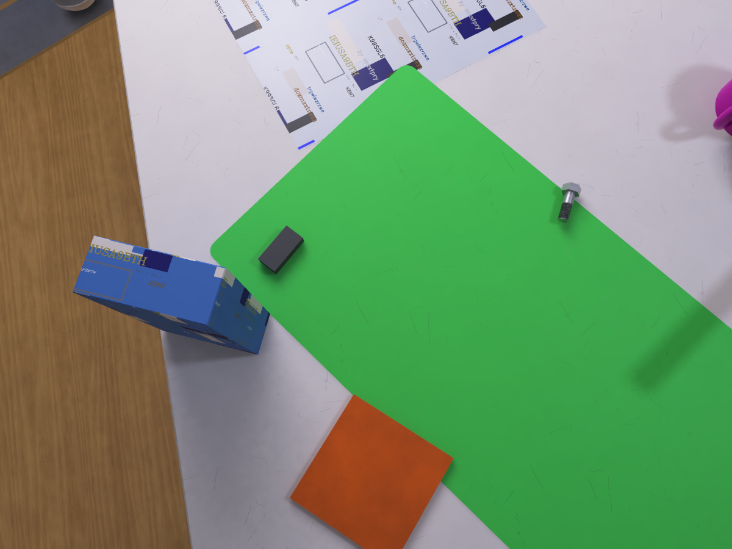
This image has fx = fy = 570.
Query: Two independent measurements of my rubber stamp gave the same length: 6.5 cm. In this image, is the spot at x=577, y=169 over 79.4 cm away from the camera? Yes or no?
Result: no
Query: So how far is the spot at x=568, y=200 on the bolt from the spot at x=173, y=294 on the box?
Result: around 37.6 cm
